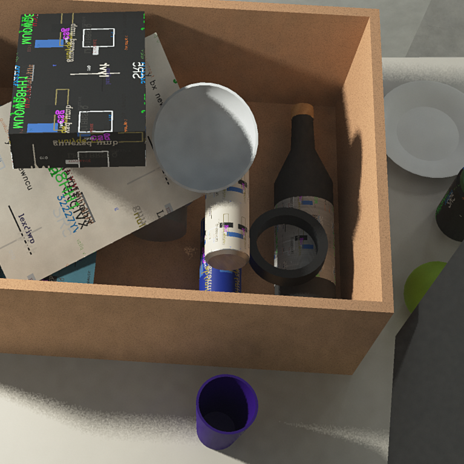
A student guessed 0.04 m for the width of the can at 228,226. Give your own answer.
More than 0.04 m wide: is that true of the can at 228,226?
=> Yes.
